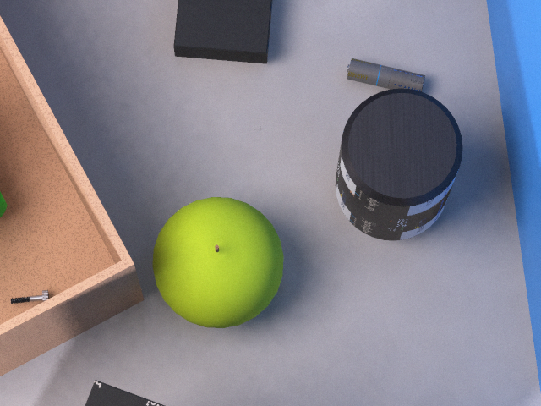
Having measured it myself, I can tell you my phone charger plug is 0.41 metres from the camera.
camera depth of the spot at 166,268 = 1.37 metres
